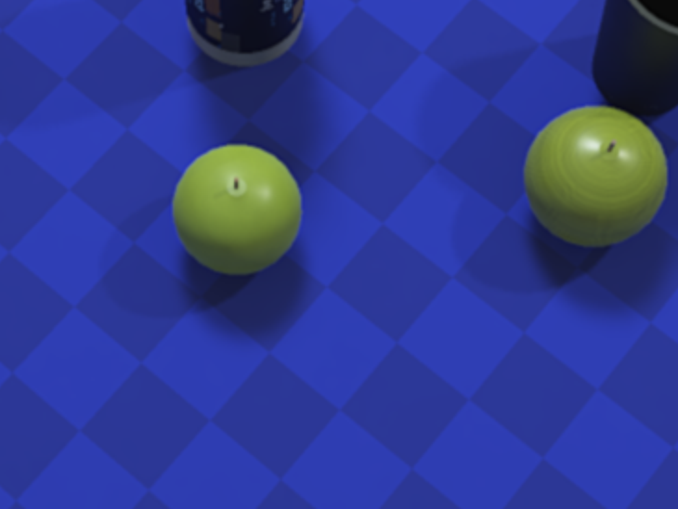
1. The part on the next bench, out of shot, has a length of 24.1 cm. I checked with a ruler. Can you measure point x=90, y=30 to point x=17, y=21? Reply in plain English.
A straight line from point x=90, y=30 to point x=17, y=21 would be 4.2 cm long.
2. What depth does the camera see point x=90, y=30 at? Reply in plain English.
The z-distance from the camera to point x=90, y=30 is 84.6 cm.
